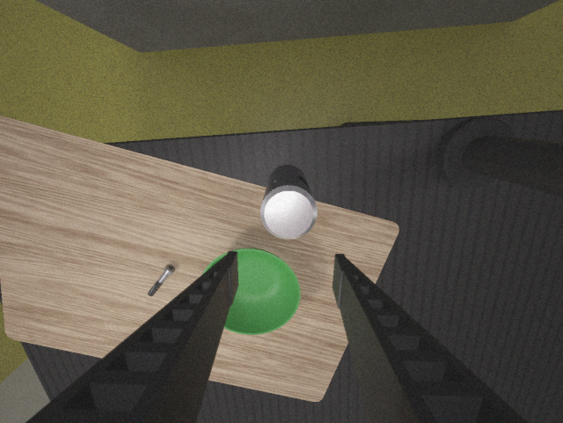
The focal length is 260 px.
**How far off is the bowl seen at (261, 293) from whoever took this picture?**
42cm

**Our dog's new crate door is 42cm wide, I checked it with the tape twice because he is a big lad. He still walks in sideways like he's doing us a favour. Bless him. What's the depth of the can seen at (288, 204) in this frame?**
23cm

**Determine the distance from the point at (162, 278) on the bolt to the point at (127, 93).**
90cm

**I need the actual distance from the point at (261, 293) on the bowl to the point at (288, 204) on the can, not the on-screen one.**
23cm

